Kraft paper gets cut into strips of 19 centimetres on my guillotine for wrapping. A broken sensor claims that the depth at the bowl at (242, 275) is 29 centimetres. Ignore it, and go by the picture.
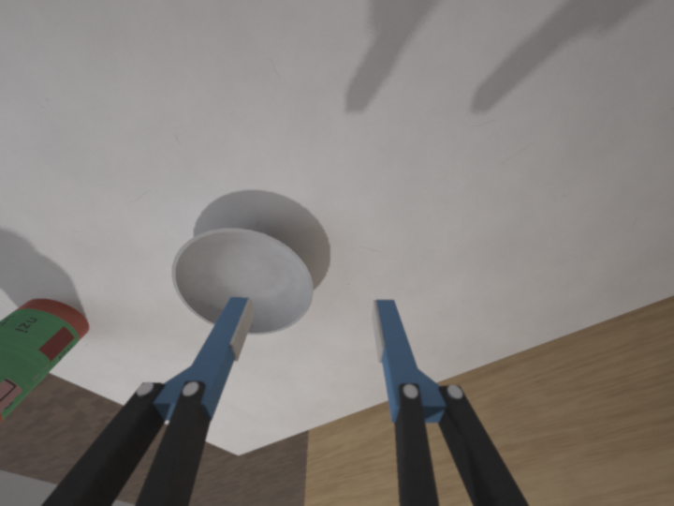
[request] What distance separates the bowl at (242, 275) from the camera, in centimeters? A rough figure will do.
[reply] 25 centimetres
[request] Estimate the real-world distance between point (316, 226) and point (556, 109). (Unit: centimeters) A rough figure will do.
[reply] 20 centimetres
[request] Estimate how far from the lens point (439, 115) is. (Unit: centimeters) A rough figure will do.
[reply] 19 centimetres
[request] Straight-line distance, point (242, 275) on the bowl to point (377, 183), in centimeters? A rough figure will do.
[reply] 15 centimetres
